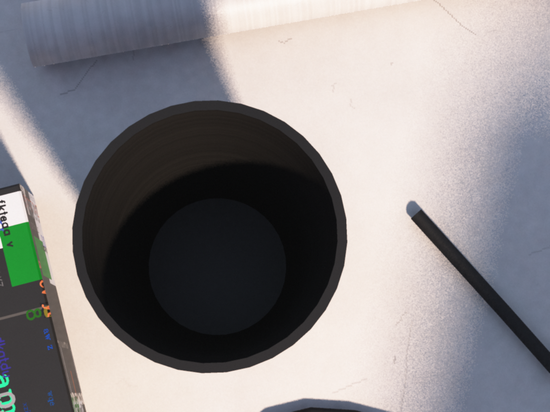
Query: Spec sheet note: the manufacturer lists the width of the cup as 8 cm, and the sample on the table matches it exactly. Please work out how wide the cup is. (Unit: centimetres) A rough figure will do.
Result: 8
